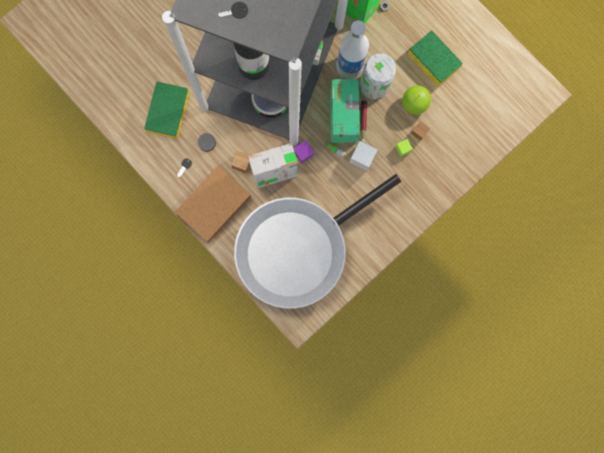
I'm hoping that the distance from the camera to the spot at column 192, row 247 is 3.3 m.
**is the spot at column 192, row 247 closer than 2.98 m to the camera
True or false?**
True

